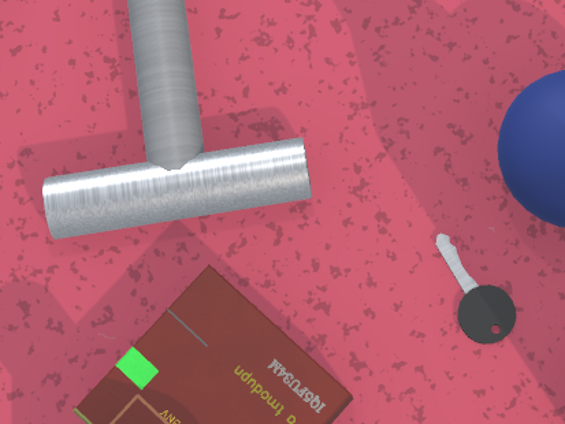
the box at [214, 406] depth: 0.597 m
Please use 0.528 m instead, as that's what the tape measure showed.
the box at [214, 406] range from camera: 0.528 m
